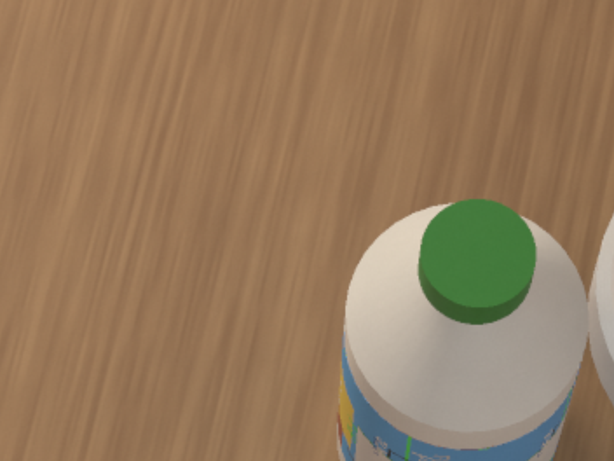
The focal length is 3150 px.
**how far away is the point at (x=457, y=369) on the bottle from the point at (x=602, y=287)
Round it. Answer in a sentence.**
From the point at (x=457, y=369) on the bottle to the point at (x=602, y=287) it is 0.12m.

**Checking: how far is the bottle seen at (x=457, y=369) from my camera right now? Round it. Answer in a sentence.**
Relative to the camera, the bottle seen at (x=457, y=369) sits at a depth of 0.83m.

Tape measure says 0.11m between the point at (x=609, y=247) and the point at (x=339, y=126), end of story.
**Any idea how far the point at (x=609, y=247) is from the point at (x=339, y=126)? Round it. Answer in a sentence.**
The Euclidean distance from the point at (x=609, y=247) to the point at (x=339, y=126) measures 0.11m.

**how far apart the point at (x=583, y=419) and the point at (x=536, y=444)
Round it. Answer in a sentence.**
The direct distance between the point at (x=583, y=419) and the point at (x=536, y=444) works out to 0.09m.

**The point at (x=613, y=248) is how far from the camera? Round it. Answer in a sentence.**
Seen from the camera, the point at (x=613, y=248) lies at a depth of 1.02m.

